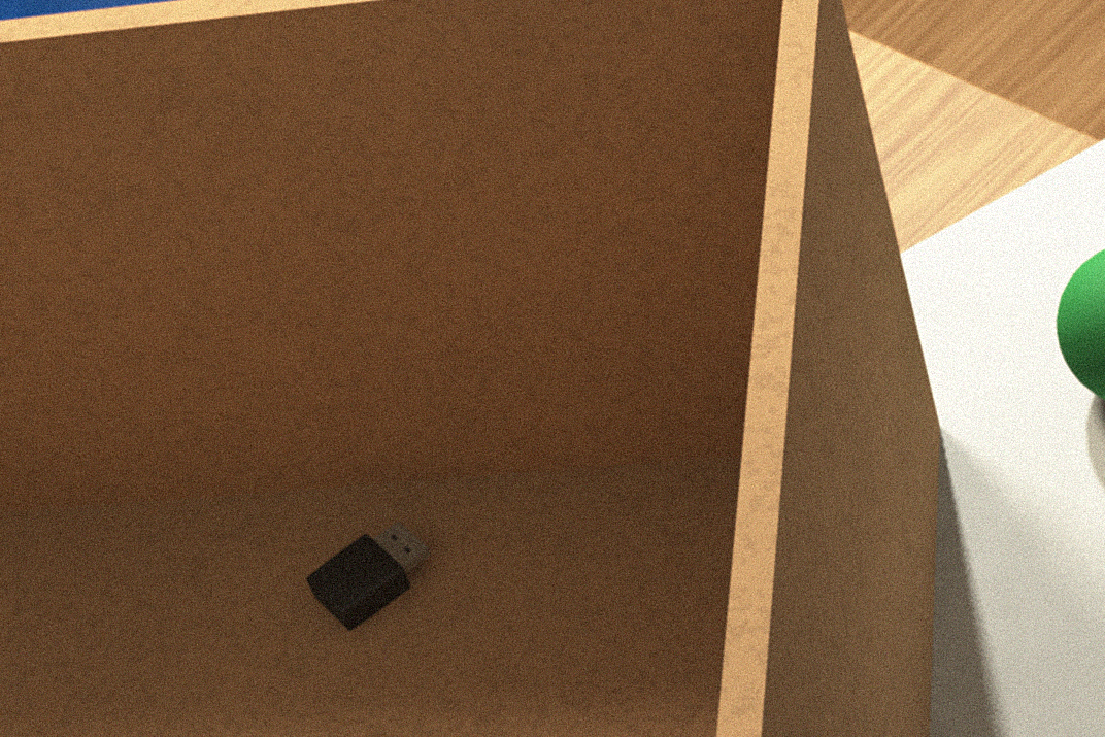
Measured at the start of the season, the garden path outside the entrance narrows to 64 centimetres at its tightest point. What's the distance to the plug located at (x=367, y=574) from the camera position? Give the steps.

True span ≈ 1.9 cm
Opposite edges: (350, 544), (392, 600)
Apparent span = √((392 − 350)² + (600 − 544)²) = 70 px
Focal length ≈ 3180 px
Distance = focal length × true span / apparent span = 3180 × 1.9 / 70 = 86.3 cm
